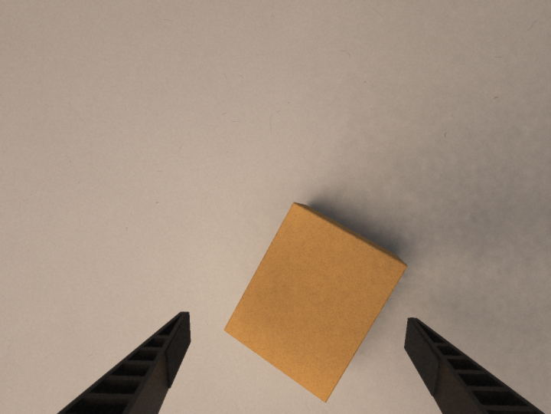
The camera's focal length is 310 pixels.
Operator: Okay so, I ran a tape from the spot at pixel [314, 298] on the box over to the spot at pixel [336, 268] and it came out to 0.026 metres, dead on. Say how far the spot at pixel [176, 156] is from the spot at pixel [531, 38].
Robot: About 0.318 metres.
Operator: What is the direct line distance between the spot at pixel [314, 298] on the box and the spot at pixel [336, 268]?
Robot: 0.026 metres.
